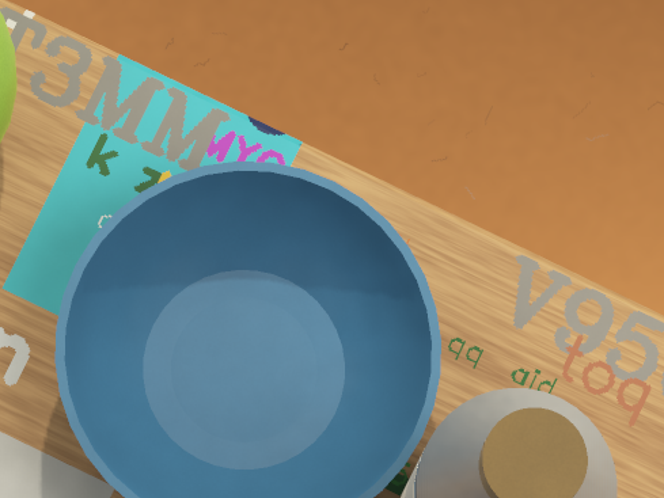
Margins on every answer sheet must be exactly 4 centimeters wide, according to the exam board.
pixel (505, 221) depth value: 242 centimeters
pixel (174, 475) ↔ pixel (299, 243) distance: 8 centimeters
